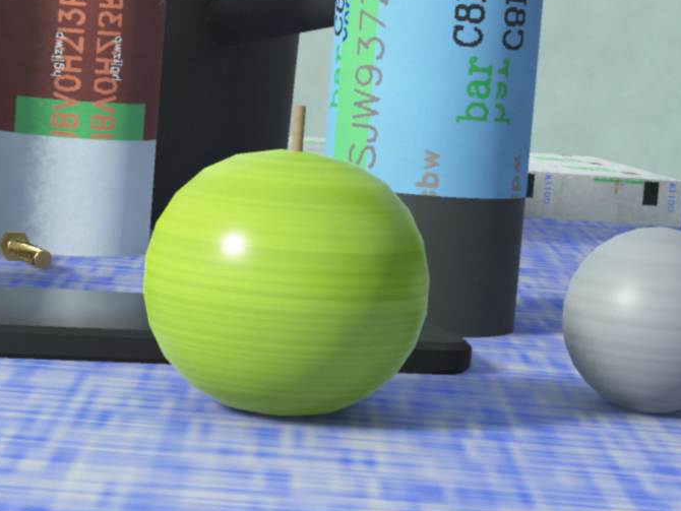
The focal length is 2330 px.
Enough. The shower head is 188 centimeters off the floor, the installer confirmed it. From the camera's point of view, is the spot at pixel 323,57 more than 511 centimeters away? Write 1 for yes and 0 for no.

0

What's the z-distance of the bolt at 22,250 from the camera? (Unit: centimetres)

I'd say 75 centimeters.

